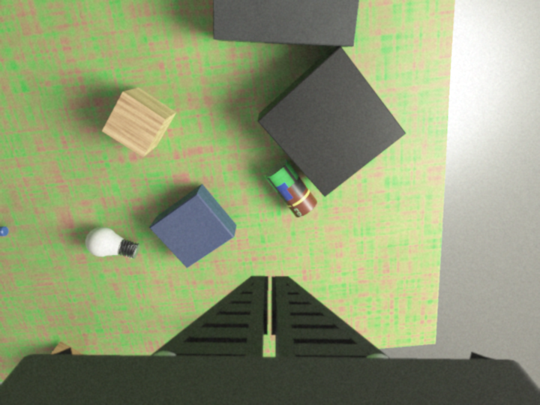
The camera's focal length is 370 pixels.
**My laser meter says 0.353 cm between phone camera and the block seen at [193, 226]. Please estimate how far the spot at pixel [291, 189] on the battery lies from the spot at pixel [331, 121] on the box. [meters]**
Approx. 0.073 m.

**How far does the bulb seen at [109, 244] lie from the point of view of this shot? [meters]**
Approx. 0.365 m.

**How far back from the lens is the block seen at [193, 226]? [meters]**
0.353 cm can't be right. It looks like about 0.353 m.

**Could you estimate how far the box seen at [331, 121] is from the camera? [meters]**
Approx. 0.302 m.

